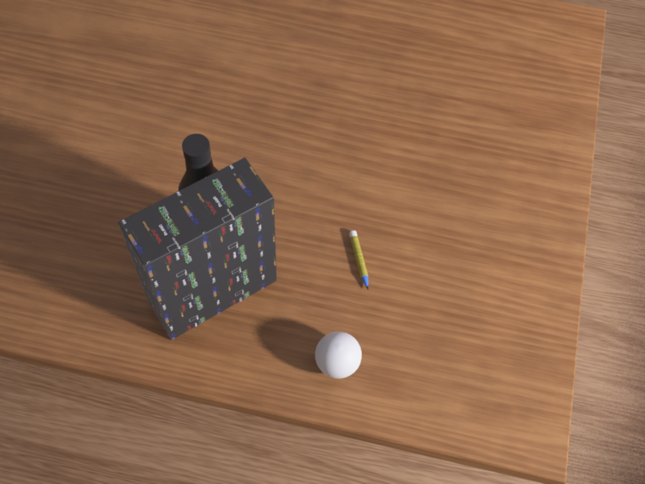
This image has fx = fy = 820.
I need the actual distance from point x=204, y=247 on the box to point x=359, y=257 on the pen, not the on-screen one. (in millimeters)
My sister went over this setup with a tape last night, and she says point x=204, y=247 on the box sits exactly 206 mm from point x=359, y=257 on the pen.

206 mm.

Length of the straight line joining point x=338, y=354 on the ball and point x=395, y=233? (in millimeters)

168 mm.

